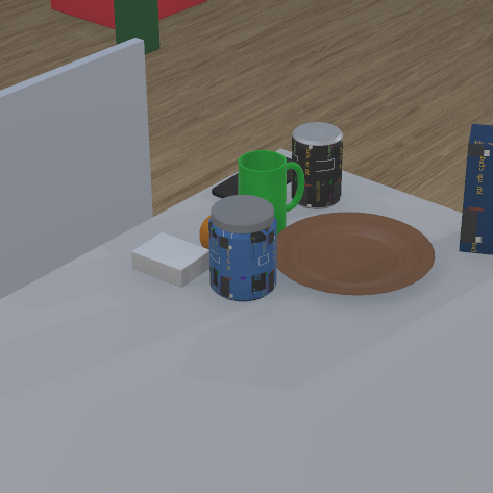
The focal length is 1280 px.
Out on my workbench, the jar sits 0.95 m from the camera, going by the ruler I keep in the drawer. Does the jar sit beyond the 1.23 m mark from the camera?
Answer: no
